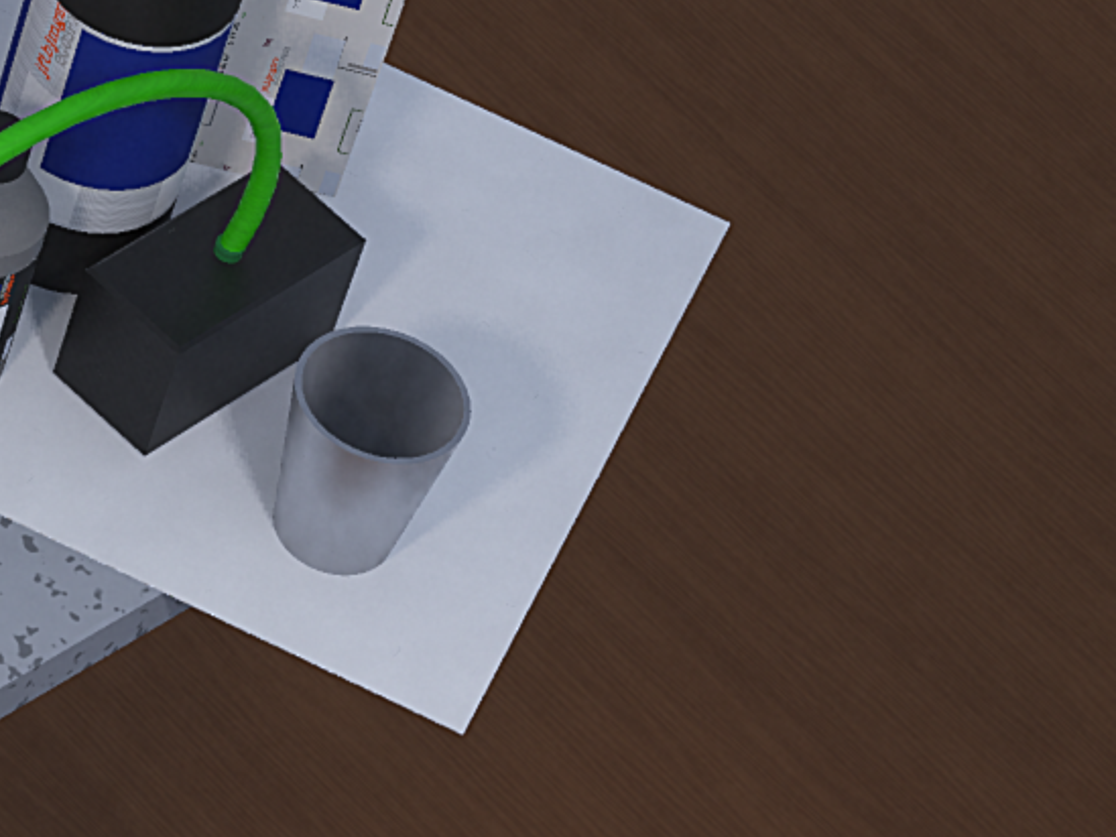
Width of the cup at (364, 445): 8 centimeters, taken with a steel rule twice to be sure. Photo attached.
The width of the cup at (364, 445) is 8 centimeters.
